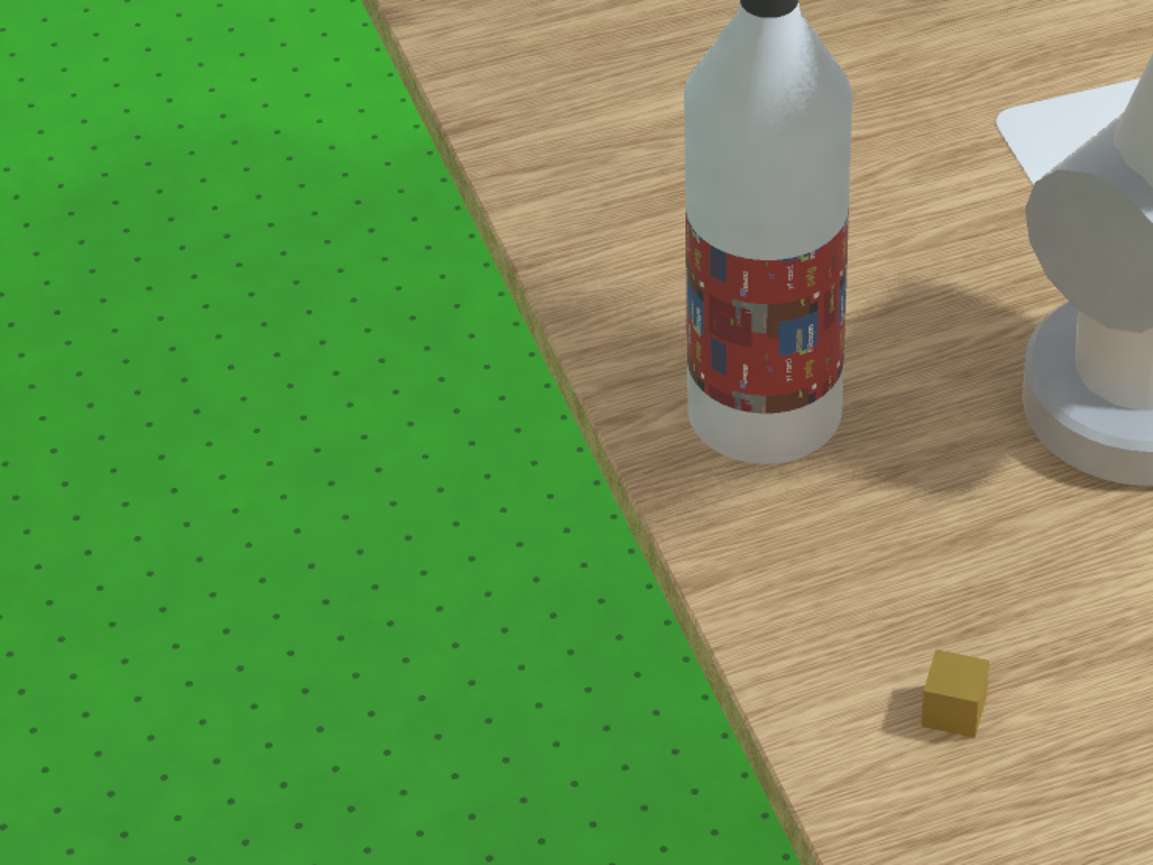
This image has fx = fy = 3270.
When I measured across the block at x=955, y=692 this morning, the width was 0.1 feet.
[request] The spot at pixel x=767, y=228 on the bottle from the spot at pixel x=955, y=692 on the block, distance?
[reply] approximately 0.8 feet
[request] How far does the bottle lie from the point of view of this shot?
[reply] approximately 5.5 feet
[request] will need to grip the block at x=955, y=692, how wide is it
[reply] 0.1 feet
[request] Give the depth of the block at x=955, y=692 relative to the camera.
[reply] approximately 5.4 feet
